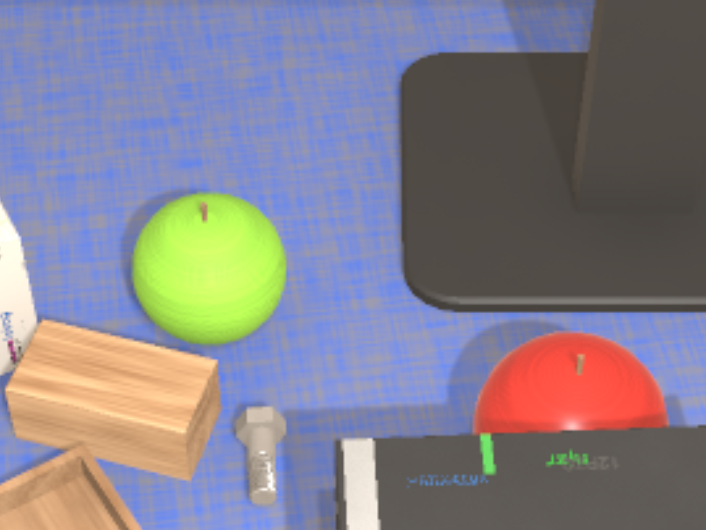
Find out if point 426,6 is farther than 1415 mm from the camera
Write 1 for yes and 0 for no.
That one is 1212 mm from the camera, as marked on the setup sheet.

0

